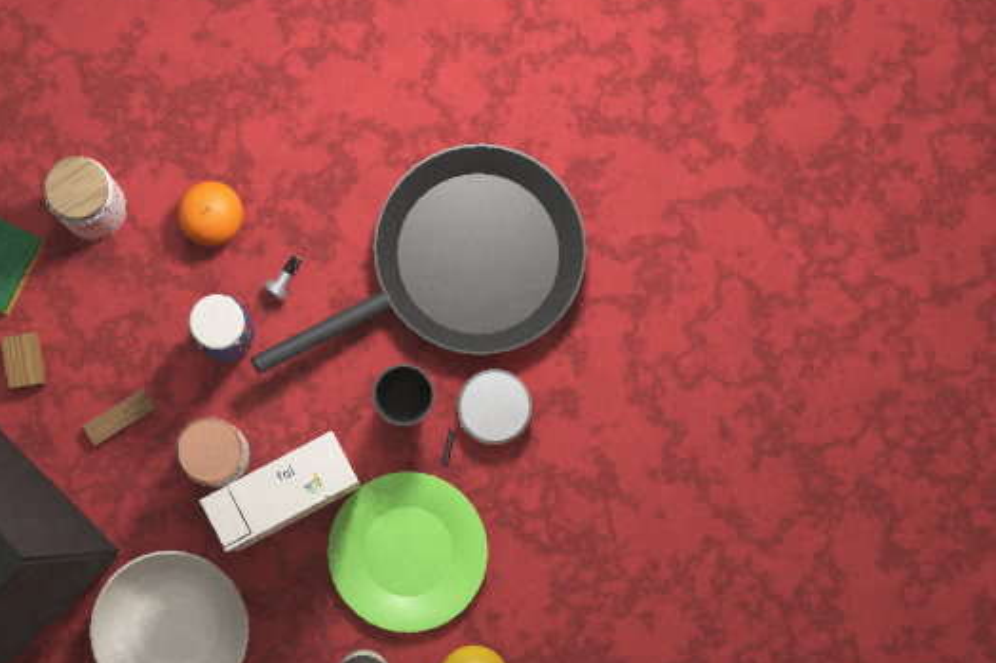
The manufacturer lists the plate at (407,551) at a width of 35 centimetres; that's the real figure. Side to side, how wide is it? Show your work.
Actual size ≈ 35.0 cm (given)
Answer: 35.0 cm
